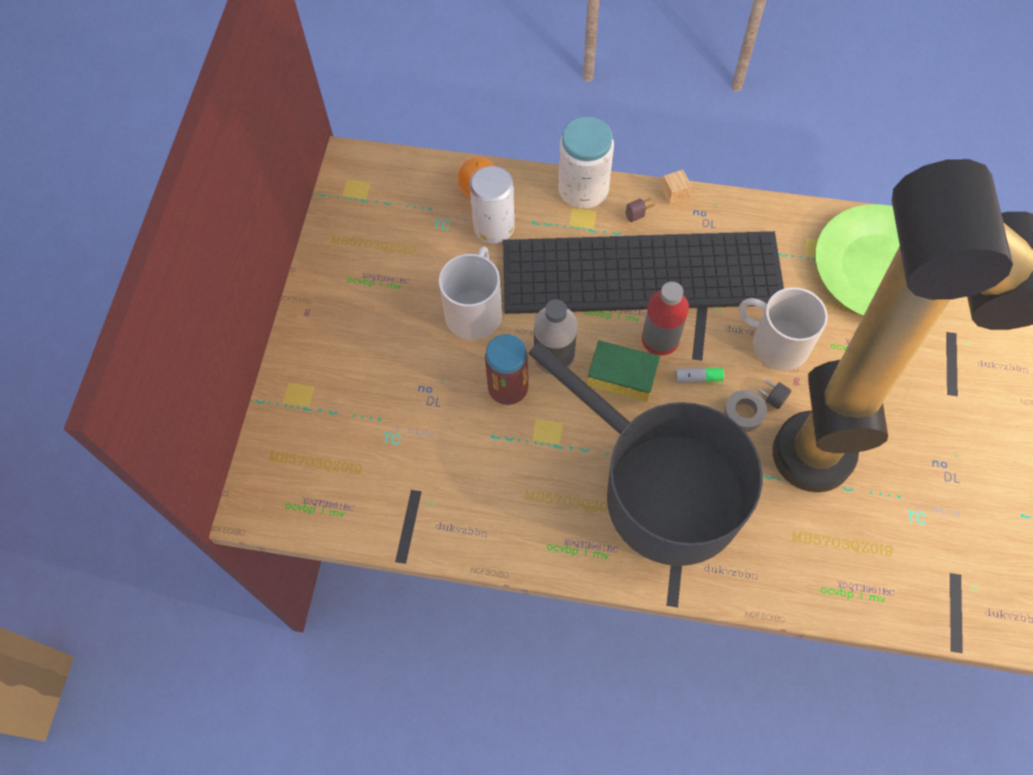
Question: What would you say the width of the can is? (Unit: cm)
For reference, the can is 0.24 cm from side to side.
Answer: Roughly 6 cm. The 0.24 cm figure must have the wrong number or unit.

